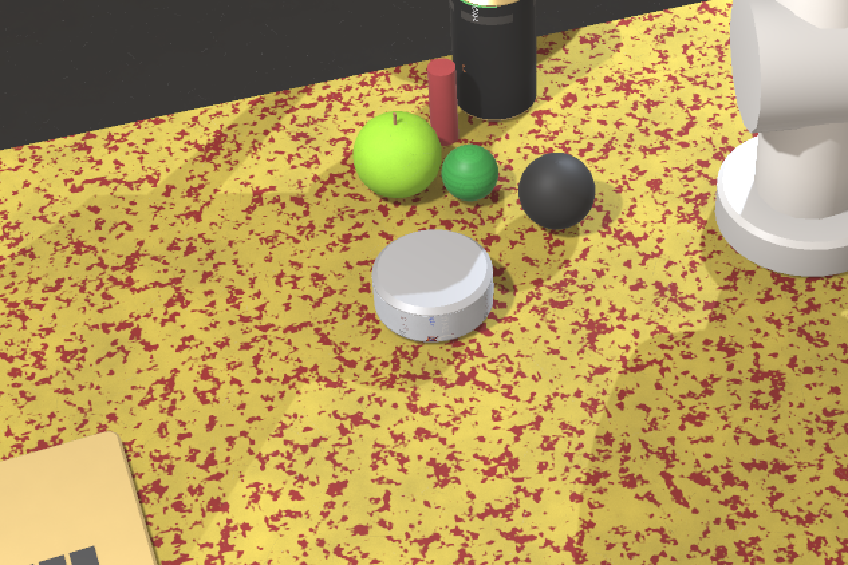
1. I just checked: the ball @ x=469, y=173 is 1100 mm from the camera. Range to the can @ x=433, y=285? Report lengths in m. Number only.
1.04
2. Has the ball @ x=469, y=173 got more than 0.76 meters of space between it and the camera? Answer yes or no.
Yes
